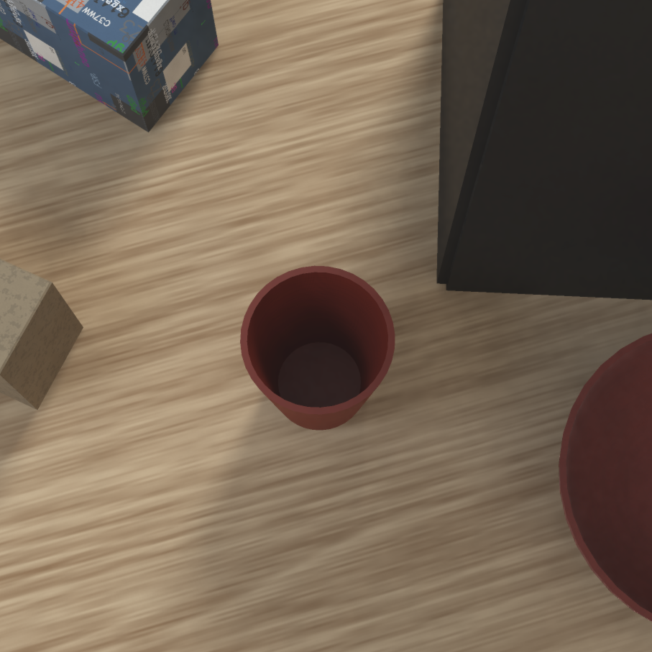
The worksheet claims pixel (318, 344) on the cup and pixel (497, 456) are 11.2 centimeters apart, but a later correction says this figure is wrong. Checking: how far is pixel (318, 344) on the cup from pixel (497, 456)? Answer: around 10.4 centimeters
